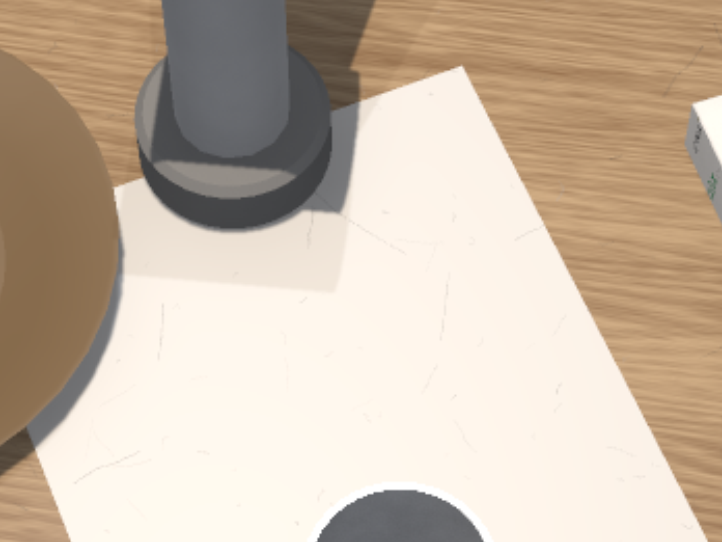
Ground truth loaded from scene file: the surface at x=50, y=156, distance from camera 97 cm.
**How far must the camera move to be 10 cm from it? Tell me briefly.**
That comes to 87 cm.

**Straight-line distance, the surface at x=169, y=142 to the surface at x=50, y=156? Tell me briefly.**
5 cm

